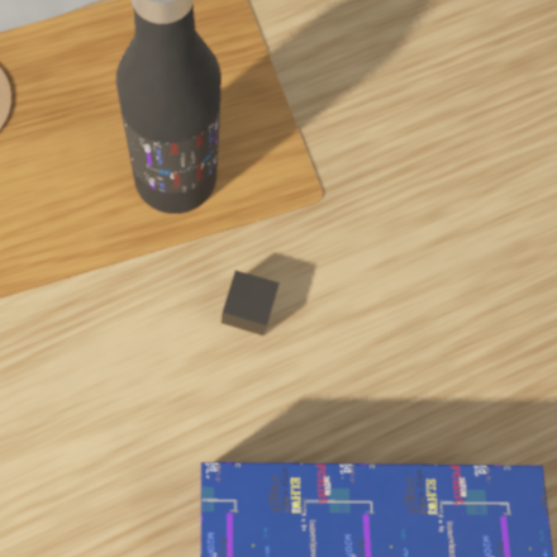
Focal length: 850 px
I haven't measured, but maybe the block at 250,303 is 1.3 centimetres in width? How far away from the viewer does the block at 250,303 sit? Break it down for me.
Physical span ≈ 3.0 cm
Endpoints: (226, 296), (271, 309)
Span in pixels = √((271 - 226)² + (309 - 296)²) = 47 px
Distance = focal length × physical span / span in pixels = 850 × 3.0 / 47 = 54.3 cm
